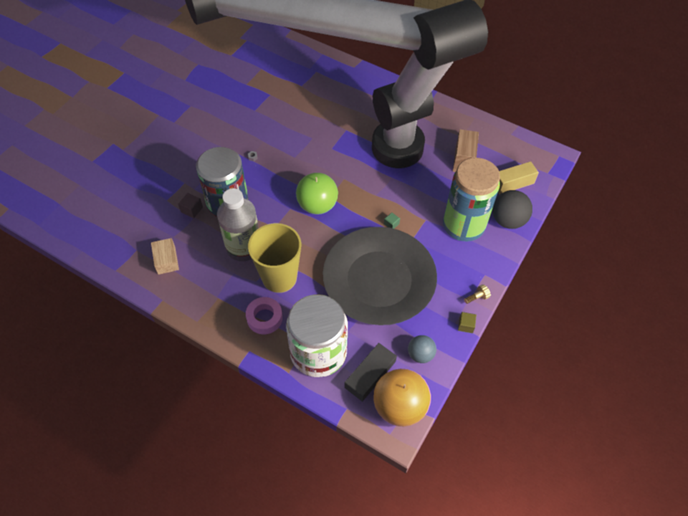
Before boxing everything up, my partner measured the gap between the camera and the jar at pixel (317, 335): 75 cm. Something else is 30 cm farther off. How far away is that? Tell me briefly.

That comes to 105 cm.

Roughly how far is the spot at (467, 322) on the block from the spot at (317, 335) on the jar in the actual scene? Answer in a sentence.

Taking depth into account, the spot at (467, 322) on the block and the spot at (317, 335) on the jar are 20.8 cm apart.

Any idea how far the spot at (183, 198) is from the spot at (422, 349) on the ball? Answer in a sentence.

The vector from the spot at (422, 349) on the ball to the spot at (183, 198) has a length of 39.8 cm.

